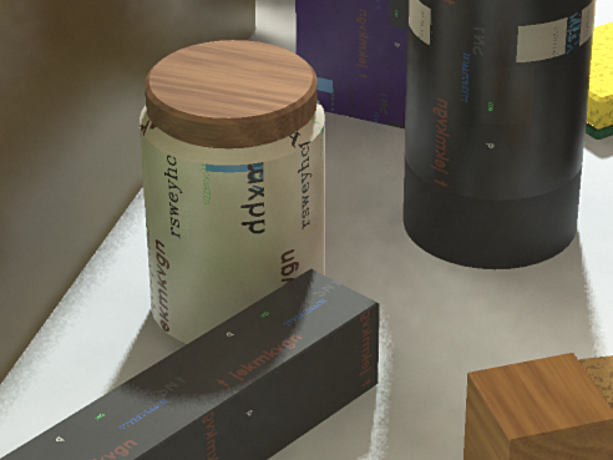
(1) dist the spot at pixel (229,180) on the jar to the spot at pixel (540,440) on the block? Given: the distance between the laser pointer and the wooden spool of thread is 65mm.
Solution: 175mm
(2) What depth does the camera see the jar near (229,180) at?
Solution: 824mm
